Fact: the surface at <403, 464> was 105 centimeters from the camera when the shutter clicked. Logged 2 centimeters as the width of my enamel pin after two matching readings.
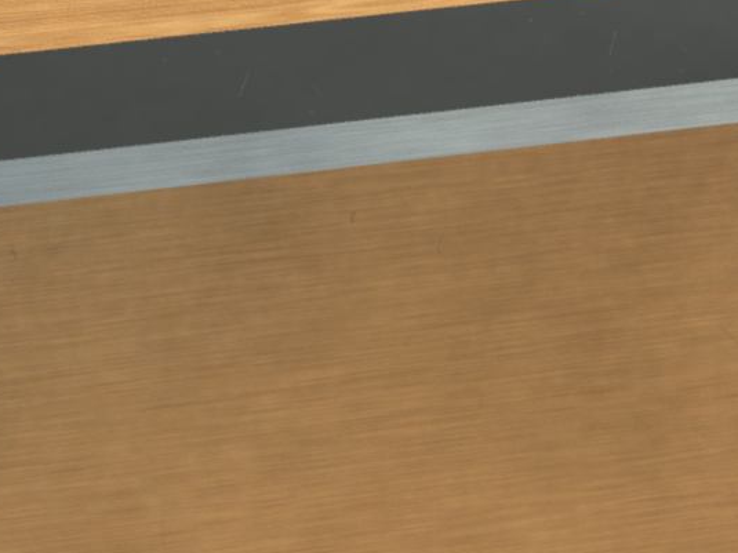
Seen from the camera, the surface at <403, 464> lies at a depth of 105 centimeters.
